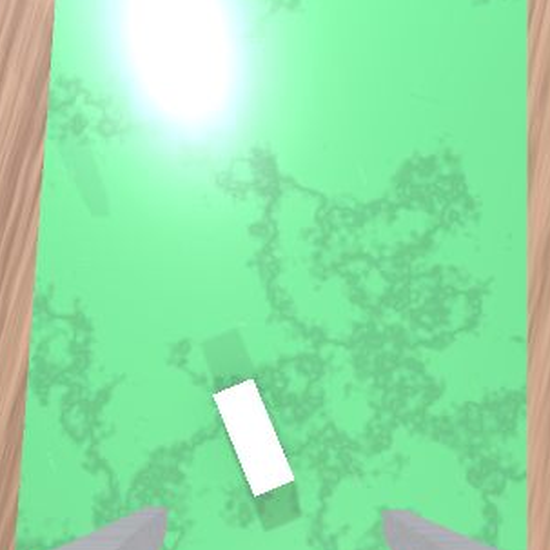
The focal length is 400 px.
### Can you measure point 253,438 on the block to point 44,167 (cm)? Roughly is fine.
Looks like 20 cm.

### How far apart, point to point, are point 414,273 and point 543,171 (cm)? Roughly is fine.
9 cm or so.

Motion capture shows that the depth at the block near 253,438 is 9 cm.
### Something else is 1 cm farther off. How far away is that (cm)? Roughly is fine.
That would be 10 cm.

